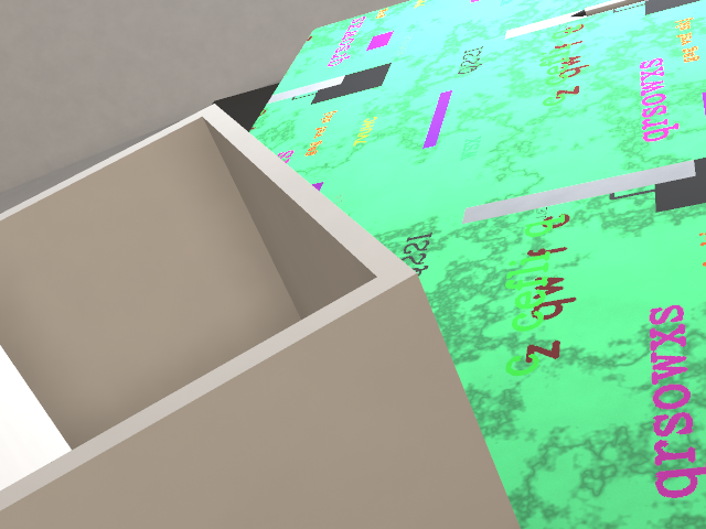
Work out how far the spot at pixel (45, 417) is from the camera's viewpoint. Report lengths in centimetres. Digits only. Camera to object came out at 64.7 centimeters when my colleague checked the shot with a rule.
64.7
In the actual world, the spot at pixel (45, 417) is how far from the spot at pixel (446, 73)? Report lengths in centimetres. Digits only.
54.7
